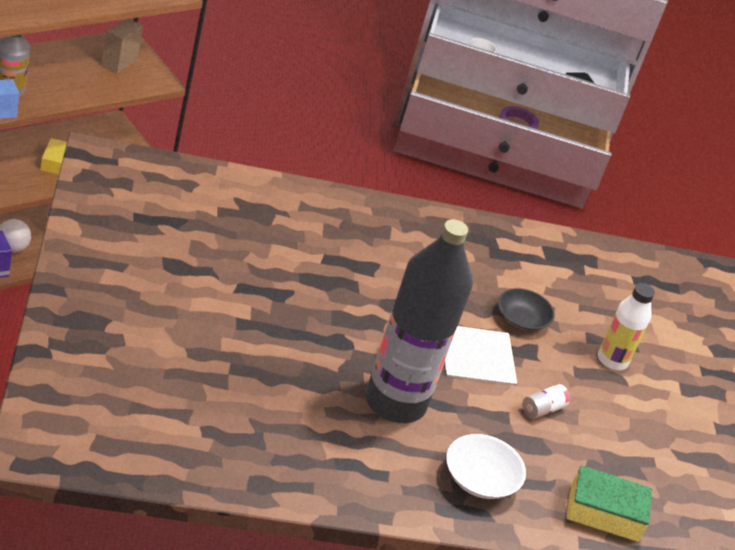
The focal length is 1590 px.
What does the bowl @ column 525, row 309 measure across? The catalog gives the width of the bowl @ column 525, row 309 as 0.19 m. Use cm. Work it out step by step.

Actual span ≈ 19.0 cm, as given
Answer: 19.0 cm
